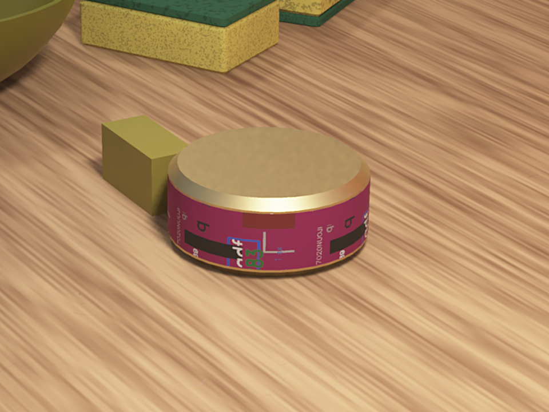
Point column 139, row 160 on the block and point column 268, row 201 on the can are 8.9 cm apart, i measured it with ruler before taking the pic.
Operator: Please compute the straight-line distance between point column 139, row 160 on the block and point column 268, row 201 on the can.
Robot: 8.9 cm
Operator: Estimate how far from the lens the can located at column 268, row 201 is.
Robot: 74.2 cm
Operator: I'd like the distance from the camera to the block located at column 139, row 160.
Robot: 80.9 cm
